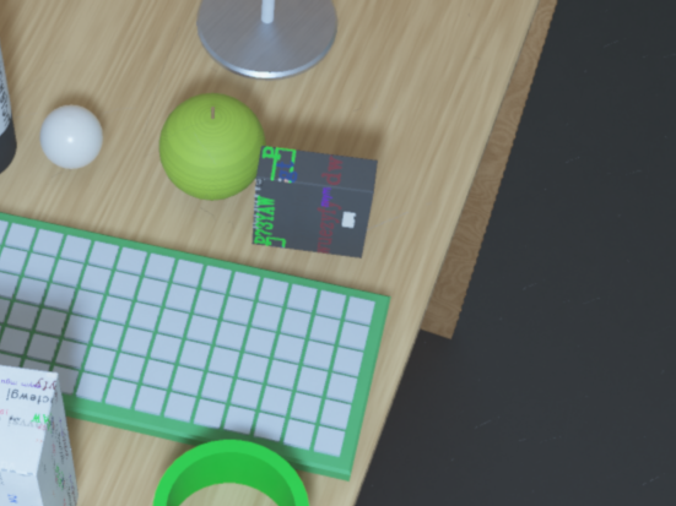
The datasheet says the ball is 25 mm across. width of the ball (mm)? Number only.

25

